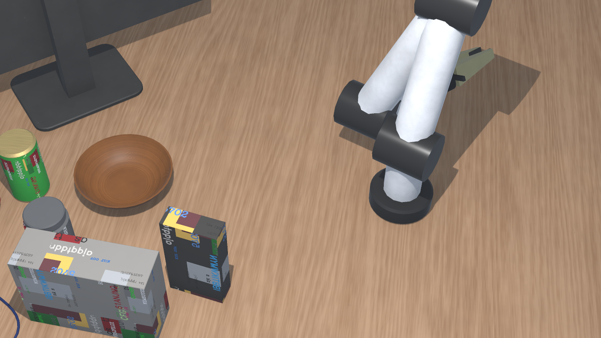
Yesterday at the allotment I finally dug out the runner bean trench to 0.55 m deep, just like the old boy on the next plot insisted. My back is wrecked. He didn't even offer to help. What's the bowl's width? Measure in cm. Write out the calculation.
Depth ≈ 148.9 cm
Endpoints: (74, 172), (171, 172)
Span in pixels = 171 − 74 = 97 px
Focal length ≈ 860 px
Physical span = depth × span in pixels / focal length = 148.9 × 97 / 860 = 16.8 cm
